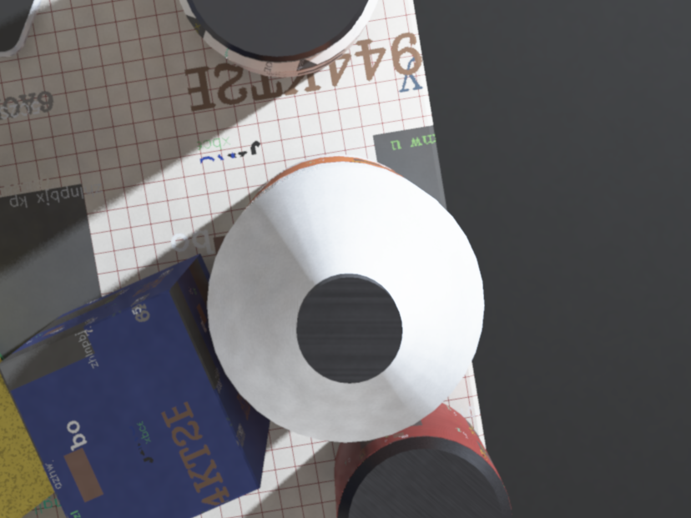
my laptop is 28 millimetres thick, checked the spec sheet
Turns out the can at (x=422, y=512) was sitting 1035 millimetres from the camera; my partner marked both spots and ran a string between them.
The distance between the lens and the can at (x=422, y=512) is 1035 millimetres.
